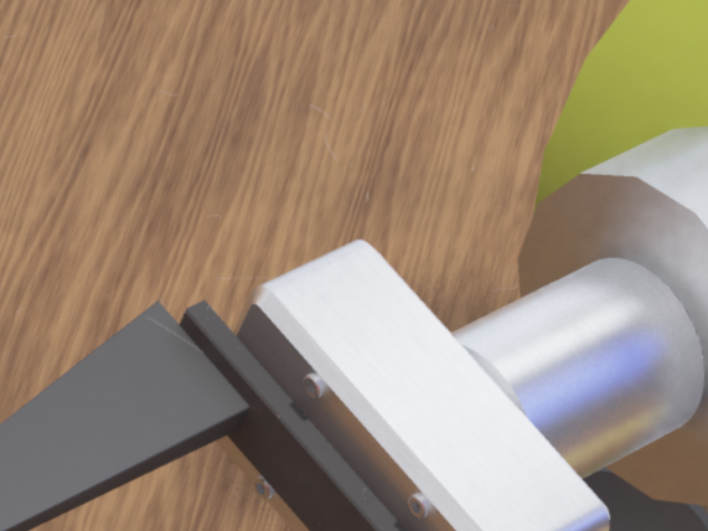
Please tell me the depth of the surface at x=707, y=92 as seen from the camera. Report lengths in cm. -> About 110.7 centimeters.
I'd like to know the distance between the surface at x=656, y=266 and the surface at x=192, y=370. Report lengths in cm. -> Around 10.8 centimeters, point to point.
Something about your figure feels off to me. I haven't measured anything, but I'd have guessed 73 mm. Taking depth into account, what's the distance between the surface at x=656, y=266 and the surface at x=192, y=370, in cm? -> It comes to 10.8 centimeters.
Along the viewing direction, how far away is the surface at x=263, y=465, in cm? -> The camera is 104.4 centimeters from the surface at x=263, y=465.
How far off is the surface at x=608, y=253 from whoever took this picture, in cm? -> Close to 109.2 centimeters.
